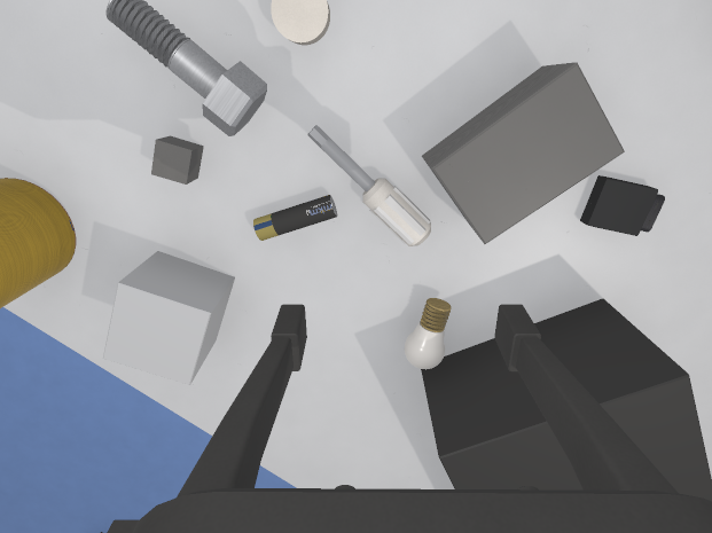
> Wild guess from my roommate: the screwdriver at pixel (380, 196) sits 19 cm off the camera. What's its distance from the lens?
Estimated at 25.8 cm.
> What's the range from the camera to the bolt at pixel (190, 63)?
The camera is 22.9 cm from the bolt at pixel (190, 63).
